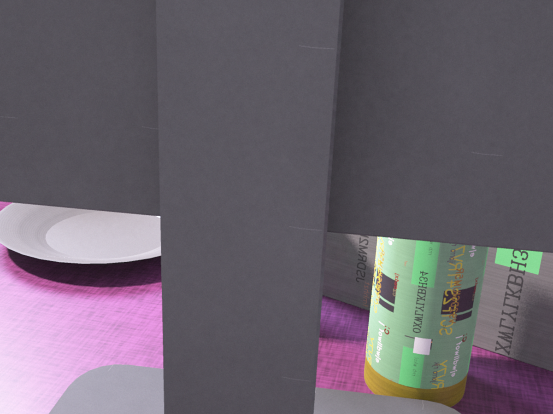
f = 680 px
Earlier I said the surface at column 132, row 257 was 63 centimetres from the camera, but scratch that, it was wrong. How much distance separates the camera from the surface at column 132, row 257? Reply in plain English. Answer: The surface at column 132, row 257 has a depth from the camera of 51.2 centimetres.
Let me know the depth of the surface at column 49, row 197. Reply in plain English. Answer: Seen from the camera, the surface at column 49, row 197 lies at a depth of 26.1 centimetres.
